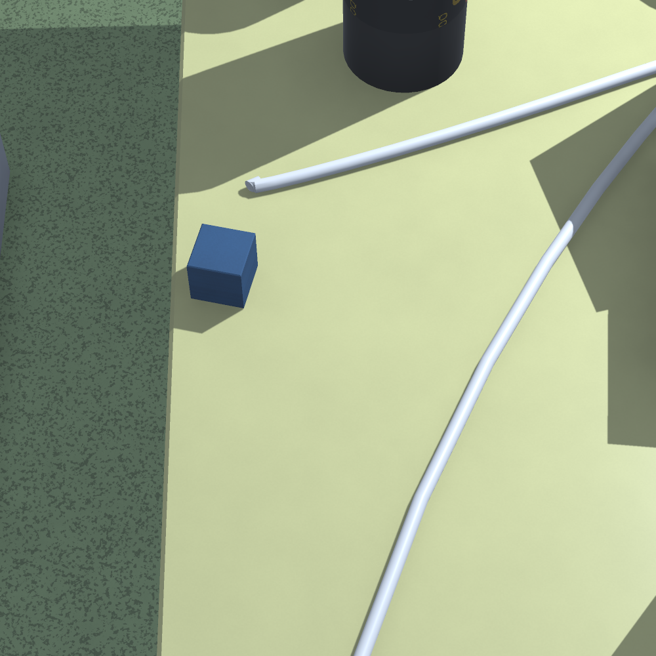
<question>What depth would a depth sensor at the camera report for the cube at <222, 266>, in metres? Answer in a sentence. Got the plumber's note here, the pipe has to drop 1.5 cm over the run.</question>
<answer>Seen from the camera, the cube at <222, 266> lies at a depth of 0.707 meters.</answer>
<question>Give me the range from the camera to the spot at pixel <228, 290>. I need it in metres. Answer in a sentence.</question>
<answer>Seen from the camera, the spot at pixel <228, 290> lies at a depth of 0.714 meters.</answer>
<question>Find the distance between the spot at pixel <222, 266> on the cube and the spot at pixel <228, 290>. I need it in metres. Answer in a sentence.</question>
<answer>The Euclidean distance from the spot at pixel <222, 266> on the cube to the spot at pixel <228, 290> measures 0.013 meters.</answer>
